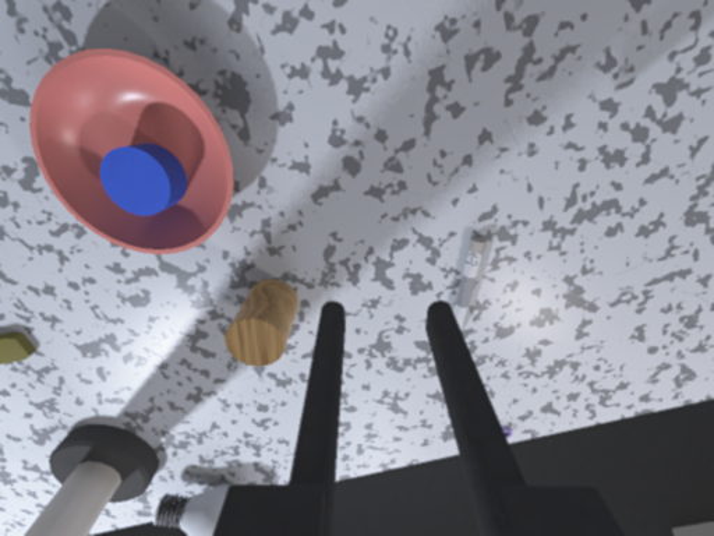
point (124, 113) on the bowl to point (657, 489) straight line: 221 cm
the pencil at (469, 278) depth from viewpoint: 23 cm
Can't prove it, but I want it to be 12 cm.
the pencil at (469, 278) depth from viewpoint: 23 cm
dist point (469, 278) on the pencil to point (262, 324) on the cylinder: 14 cm
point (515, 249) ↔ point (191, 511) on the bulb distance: 37 cm
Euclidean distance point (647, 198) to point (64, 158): 35 cm
